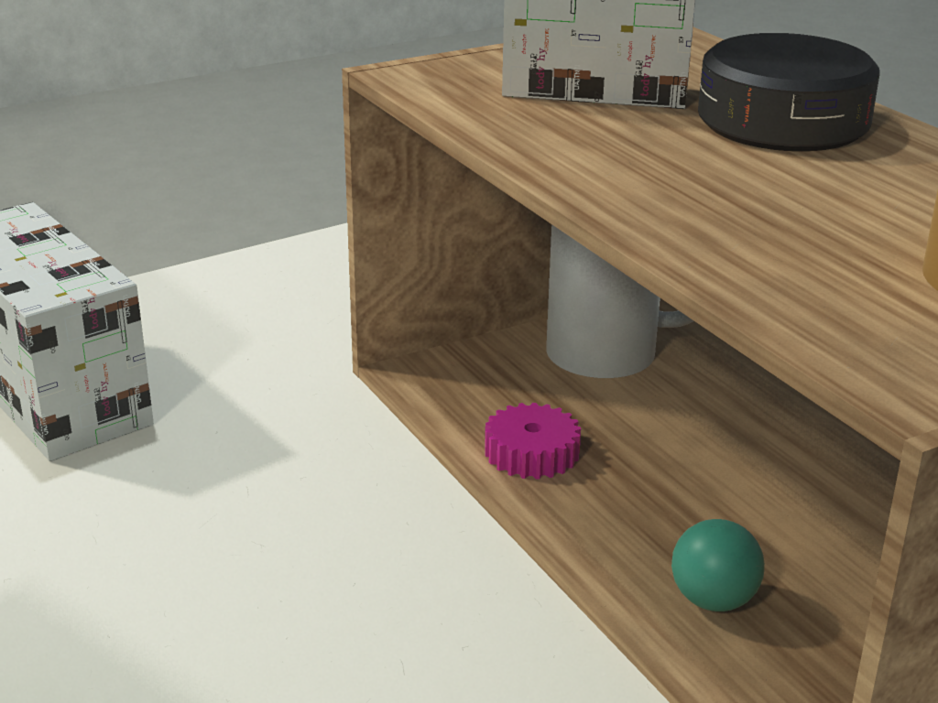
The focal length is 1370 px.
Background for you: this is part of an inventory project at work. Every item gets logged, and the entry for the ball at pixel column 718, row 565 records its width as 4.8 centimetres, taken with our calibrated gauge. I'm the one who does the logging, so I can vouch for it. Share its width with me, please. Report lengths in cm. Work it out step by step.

Real size ≈ 4.8 cm (given)
There's nothing to calculate: the width is 4.8 cm.
